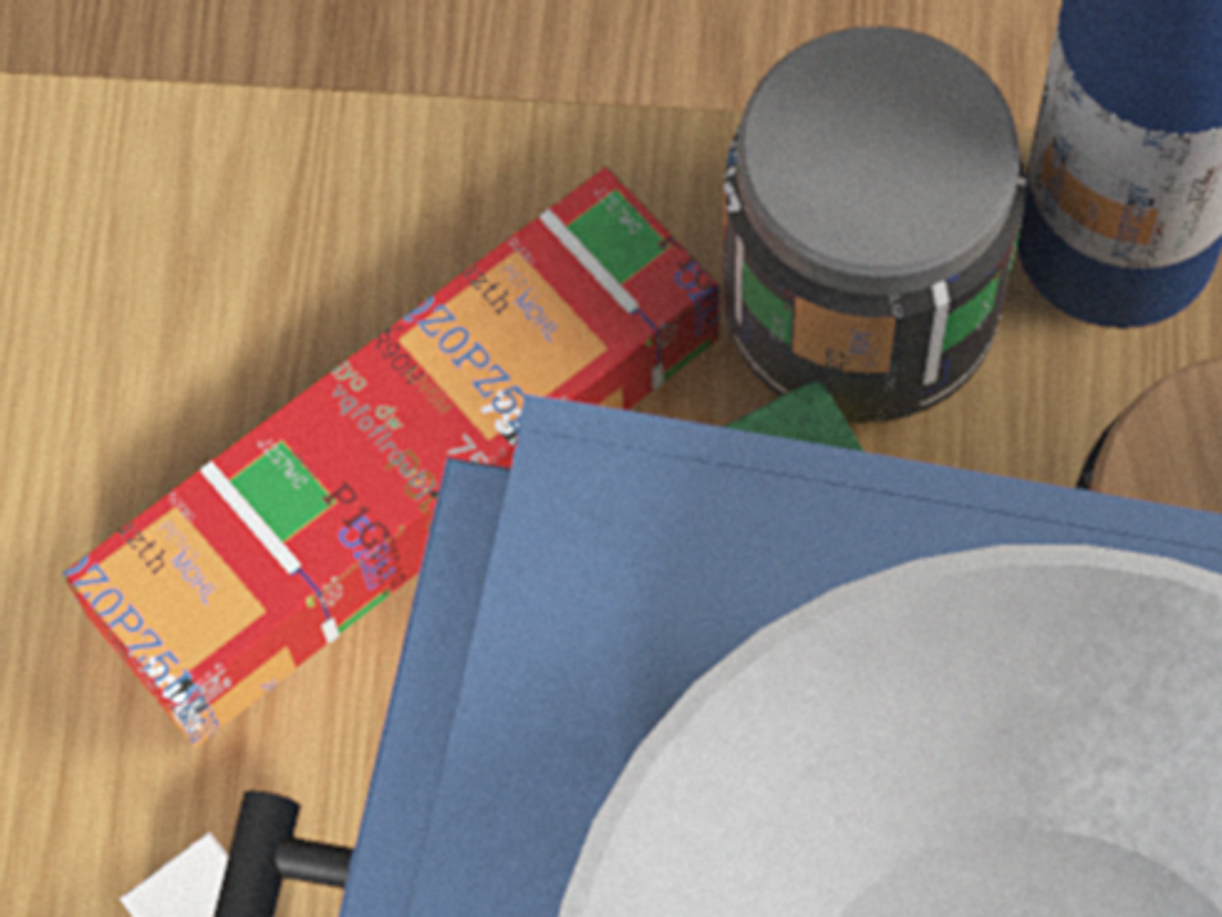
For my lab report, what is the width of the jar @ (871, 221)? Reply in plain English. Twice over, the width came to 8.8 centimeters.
The true width of the jar @ (871, 221) is 8.8 centimeters.
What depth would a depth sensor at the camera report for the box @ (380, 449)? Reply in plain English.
The camera is separated from the box @ (380, 449) by 90 centimeters.
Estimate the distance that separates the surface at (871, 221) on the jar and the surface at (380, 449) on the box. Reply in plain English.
A straight line from the surface at (871, 221) on the jar to the surface at (380, 449) on the box would be 16.7 centimeters long.
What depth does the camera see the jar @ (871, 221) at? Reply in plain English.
The jar @ (871, 221) is at a depth of 85.7 centimeters.
